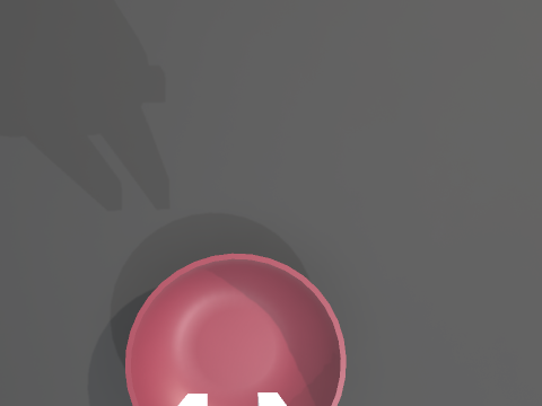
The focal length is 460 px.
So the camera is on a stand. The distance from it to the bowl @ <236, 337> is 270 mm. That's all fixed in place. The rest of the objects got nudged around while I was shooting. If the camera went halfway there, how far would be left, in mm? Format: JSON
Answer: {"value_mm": 135}
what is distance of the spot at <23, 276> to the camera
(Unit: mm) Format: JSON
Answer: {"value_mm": 263}
